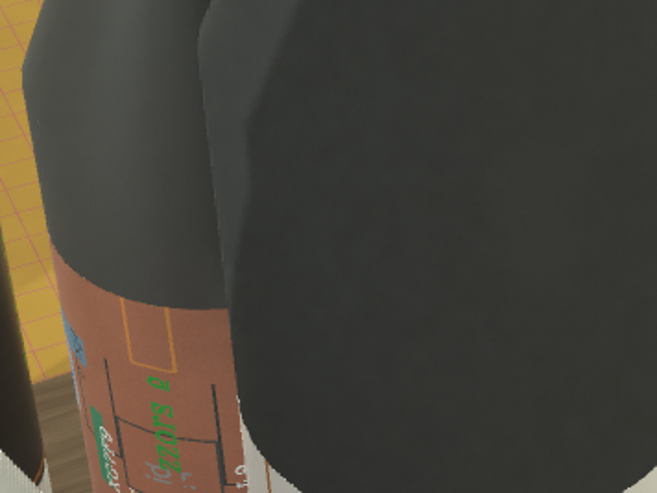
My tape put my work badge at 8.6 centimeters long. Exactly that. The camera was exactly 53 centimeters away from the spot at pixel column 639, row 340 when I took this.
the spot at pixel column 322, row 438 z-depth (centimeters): 54.5
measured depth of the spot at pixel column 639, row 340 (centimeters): 53
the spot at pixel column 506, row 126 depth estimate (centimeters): 48.1
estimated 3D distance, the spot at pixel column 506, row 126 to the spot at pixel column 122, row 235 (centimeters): 17.4
